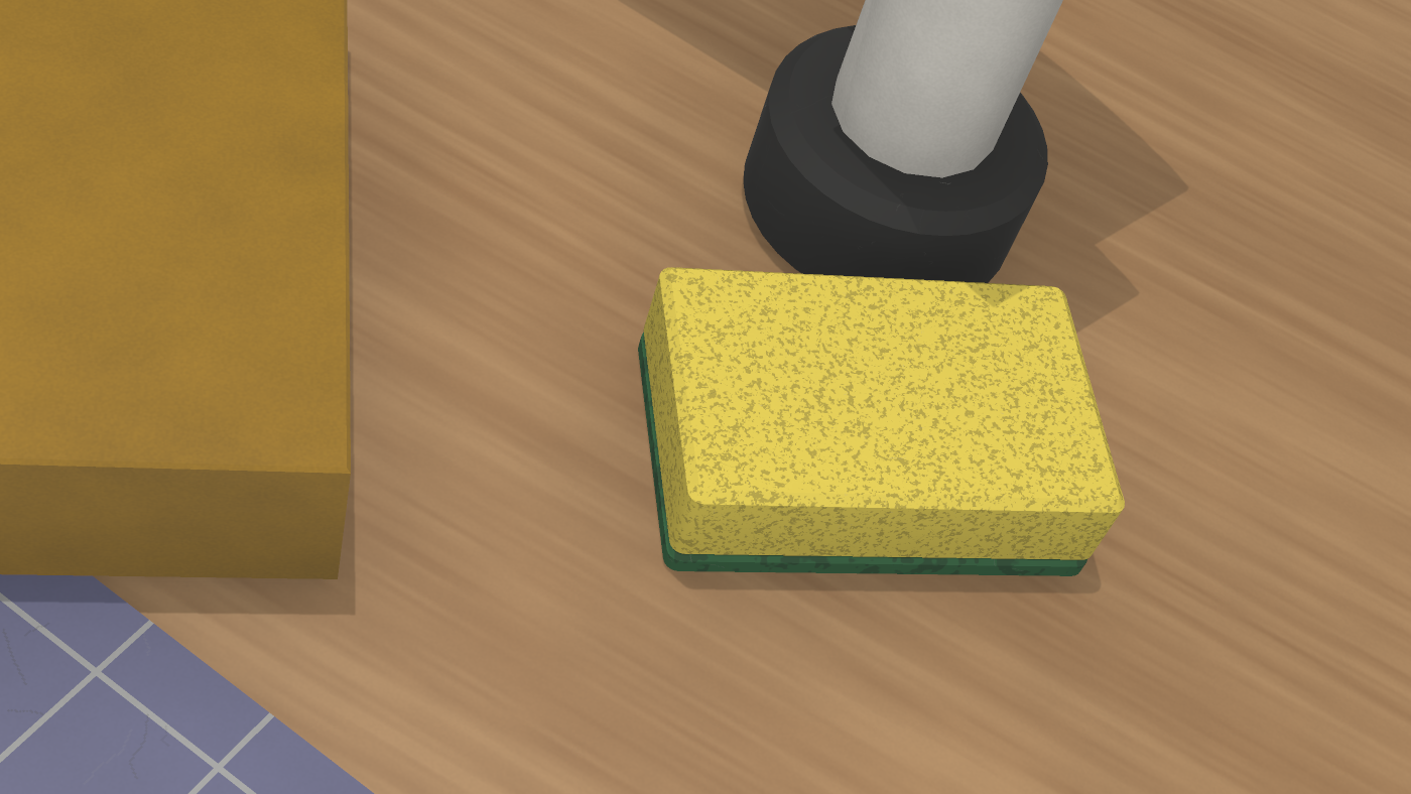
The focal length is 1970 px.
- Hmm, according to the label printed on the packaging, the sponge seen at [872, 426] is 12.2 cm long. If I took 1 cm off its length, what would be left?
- 11.2 cm
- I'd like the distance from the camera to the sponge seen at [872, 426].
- Approximately 51 cm
